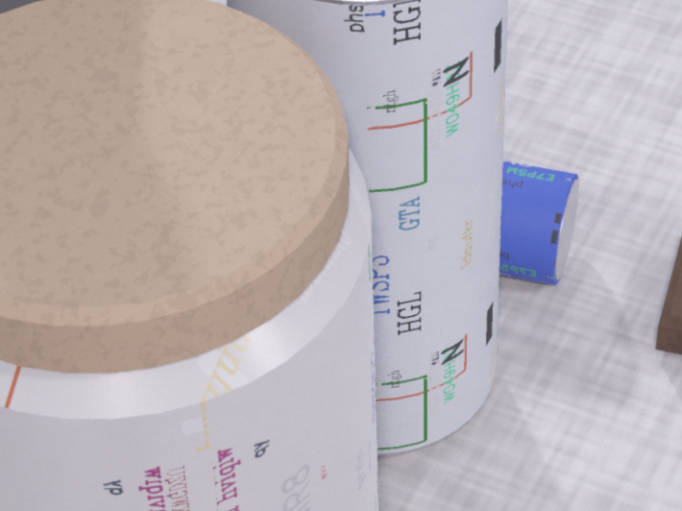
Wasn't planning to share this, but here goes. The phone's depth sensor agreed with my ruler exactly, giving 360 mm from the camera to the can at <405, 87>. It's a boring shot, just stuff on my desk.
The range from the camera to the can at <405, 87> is 360 mm.
